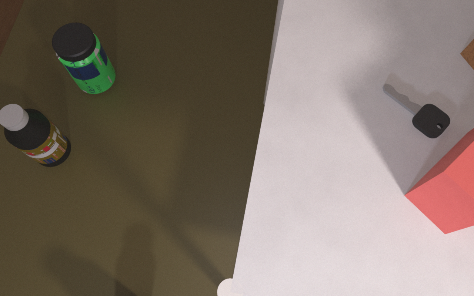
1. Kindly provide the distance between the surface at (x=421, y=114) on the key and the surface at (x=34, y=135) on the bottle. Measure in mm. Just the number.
442
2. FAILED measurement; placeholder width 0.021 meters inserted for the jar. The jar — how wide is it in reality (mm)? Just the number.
59
